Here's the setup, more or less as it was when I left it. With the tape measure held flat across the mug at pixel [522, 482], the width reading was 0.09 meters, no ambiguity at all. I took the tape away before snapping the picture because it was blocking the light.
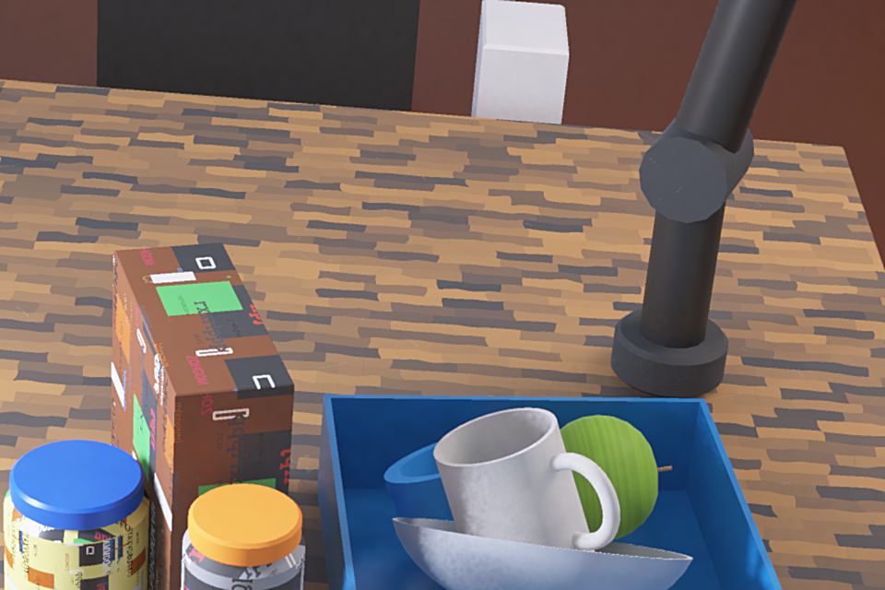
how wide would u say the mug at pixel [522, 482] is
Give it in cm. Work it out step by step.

Actual span = 9.0 cm (given)
No estimate is needed, so the answer is 9.0 cm.
